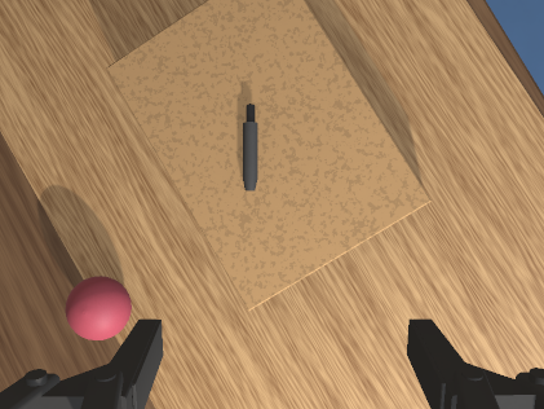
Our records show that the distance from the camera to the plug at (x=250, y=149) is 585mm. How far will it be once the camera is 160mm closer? 425mm
